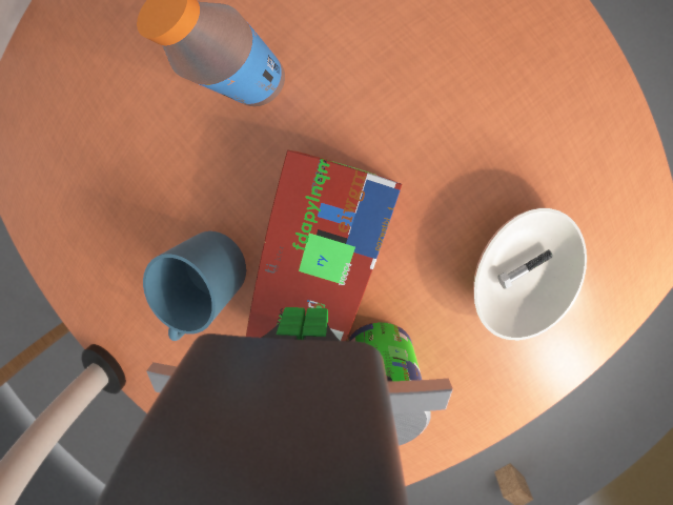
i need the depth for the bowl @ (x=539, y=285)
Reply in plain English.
The bowl @ (x=539, y=285) sits 276 mm from the camera.

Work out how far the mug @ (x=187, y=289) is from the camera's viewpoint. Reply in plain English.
Measured from the camera, the mug @ (x=187, y=289) is 284 mm away.

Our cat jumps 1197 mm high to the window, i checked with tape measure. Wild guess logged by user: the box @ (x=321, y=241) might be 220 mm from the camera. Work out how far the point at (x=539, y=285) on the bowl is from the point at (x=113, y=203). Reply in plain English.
Straight-line distance, the point at (x=539, y=285) on the bowl to the point at (x=113, y=203): 499 mm.

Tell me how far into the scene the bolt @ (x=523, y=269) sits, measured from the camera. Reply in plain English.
Relative to the camera, the bolt @ (x=523, y=269) sits at a depth of 260 mm.

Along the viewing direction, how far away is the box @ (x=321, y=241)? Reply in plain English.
The z-distance from the camera to the box @ (x=321, y=241) is 236 mm.

